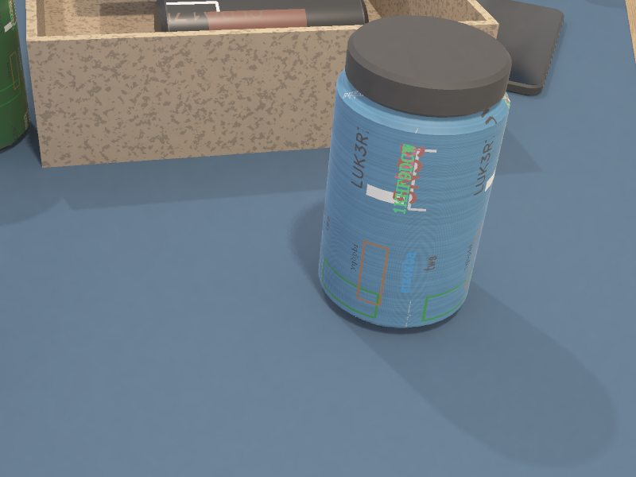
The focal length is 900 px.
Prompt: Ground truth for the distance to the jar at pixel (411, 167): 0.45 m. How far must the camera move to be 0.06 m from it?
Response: 0.39 m.

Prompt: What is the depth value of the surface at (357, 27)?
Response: 0.63 m.

